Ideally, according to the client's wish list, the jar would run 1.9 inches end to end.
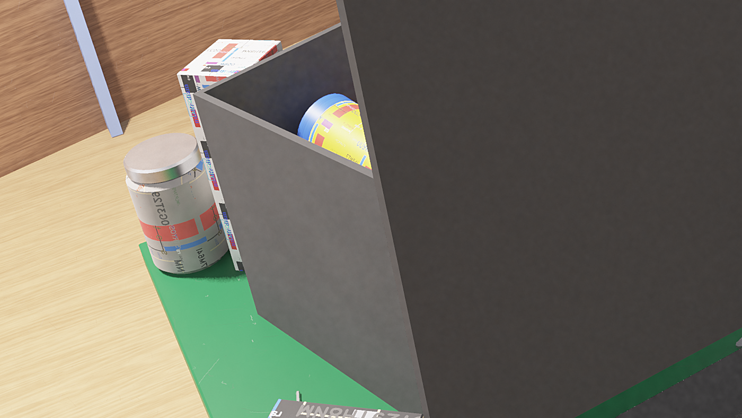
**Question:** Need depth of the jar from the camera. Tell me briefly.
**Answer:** The camera is separated from the jar by 40.6 inches.

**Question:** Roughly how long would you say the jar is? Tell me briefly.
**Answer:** The overall length of the jar works out to 5.3 inches.

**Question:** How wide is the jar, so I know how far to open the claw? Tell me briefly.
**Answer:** The true width of the jar is 2.9 inches.

